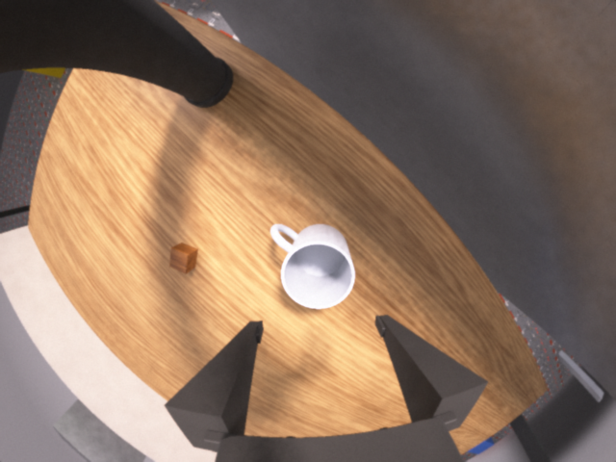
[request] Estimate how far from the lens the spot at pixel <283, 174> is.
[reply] 35.2 cm
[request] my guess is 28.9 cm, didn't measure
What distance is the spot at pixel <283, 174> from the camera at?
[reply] 35.2 cm
